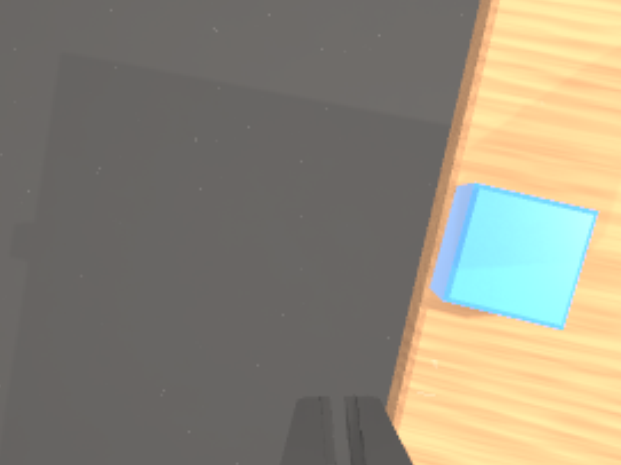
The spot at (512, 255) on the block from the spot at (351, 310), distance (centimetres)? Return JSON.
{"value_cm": 83.9}
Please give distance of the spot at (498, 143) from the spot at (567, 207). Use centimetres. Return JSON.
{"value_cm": 3.6}
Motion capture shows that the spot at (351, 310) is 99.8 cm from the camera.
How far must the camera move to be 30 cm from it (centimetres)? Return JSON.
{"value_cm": 69.8}
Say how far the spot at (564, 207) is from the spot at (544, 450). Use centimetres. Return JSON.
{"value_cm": 7.8}
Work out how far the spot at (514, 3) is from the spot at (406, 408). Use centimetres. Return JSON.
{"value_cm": 11.9}
